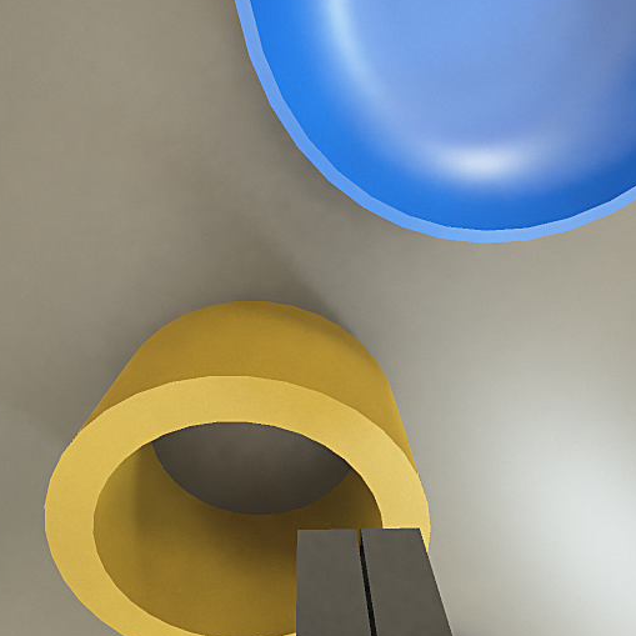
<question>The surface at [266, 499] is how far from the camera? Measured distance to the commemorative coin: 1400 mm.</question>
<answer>184 mm.</answer>
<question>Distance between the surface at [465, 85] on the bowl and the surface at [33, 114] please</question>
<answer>117 mm.</answer>
